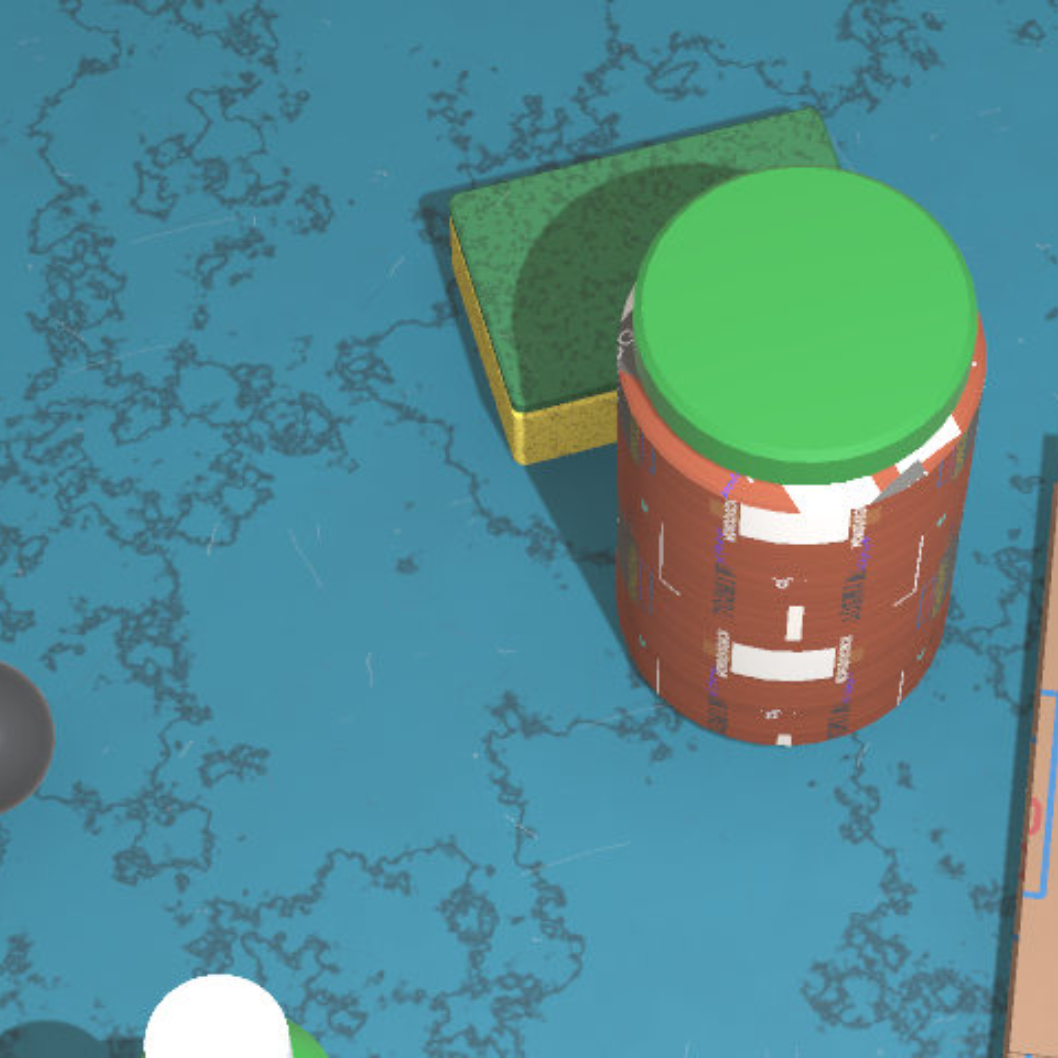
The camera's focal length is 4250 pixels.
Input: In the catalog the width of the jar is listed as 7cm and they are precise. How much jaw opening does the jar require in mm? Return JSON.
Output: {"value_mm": 70}
